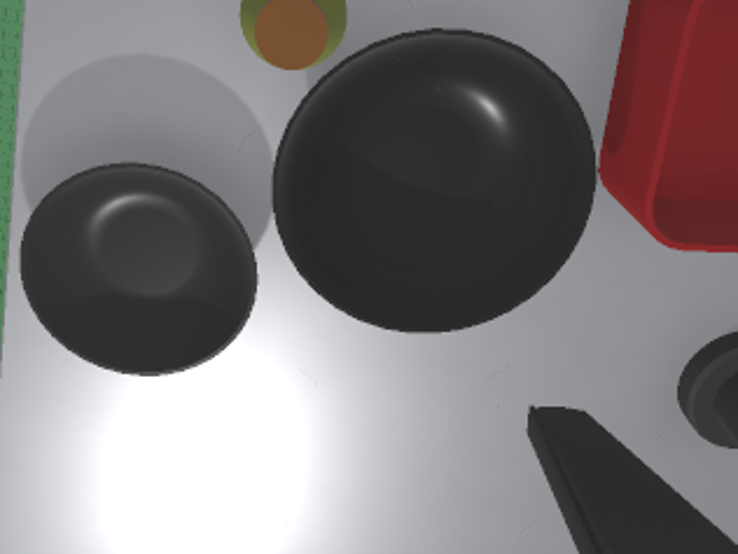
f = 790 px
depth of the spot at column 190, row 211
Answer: About 50.4 cm
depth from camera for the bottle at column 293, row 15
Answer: About 31.1 cm
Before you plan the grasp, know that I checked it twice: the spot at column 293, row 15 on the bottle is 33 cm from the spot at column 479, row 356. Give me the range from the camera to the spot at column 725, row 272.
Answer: About 56.2 cm
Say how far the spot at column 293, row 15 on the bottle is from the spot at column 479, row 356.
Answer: 33 cm
